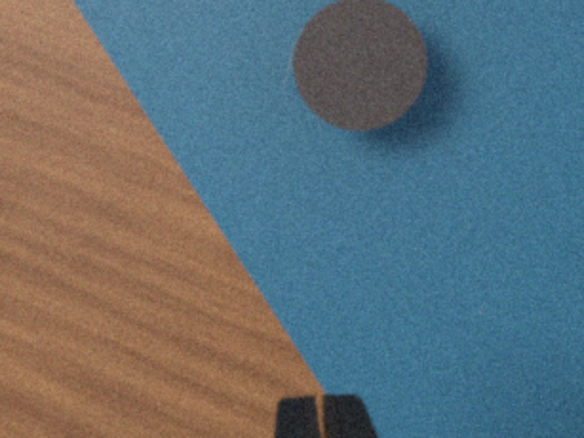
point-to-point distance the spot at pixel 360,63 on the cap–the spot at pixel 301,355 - 2.7 in
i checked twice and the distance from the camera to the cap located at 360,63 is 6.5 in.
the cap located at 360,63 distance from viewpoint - 6.5 in
